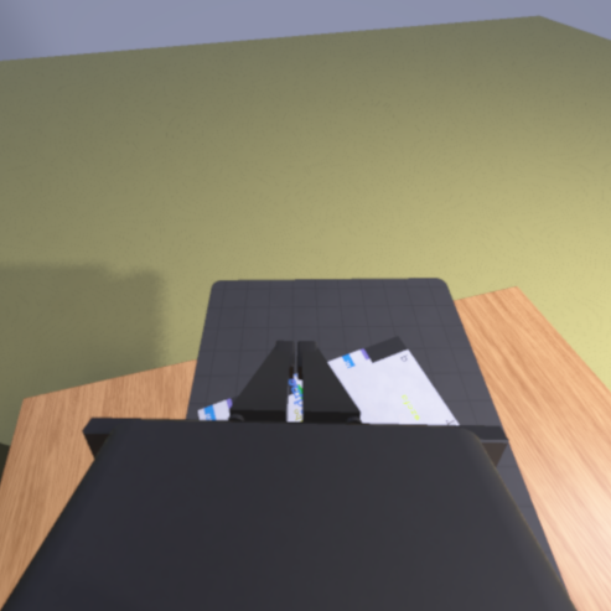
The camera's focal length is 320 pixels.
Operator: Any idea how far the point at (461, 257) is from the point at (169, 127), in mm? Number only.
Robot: 2205
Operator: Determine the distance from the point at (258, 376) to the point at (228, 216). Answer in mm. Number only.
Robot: 1697
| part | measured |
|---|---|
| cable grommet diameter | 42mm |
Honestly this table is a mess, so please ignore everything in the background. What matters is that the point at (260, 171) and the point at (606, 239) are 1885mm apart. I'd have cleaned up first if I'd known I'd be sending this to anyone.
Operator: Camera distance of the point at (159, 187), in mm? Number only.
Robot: 1823
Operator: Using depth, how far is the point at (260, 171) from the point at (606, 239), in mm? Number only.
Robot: 1885
